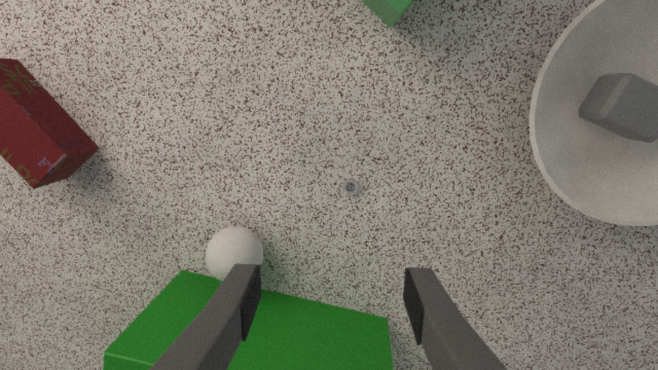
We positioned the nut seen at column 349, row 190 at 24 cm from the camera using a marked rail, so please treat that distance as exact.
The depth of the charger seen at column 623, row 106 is 19 cm.
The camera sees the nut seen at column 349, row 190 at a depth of 24 cm.
